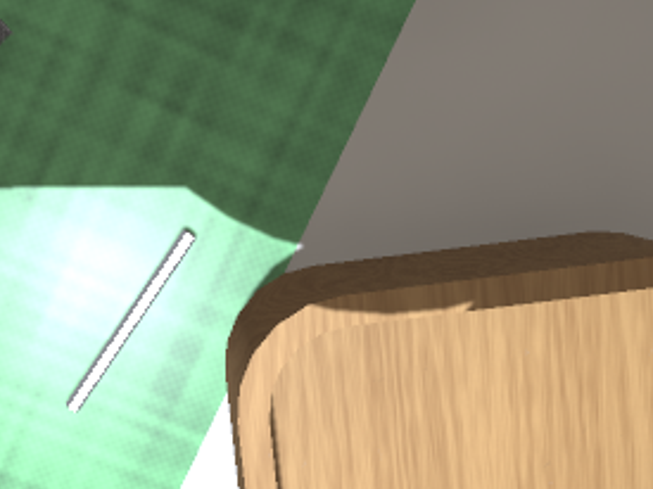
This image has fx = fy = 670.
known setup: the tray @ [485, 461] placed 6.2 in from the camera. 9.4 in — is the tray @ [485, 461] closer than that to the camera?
yes
